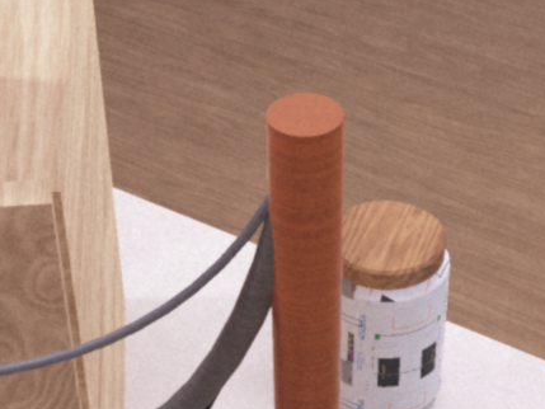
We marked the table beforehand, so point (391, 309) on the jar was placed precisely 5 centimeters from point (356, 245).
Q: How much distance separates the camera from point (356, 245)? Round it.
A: About 106 centimeters
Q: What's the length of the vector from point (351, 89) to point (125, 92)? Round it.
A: About 40 centimeters
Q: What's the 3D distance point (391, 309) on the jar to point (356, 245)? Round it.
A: 5 centimeters
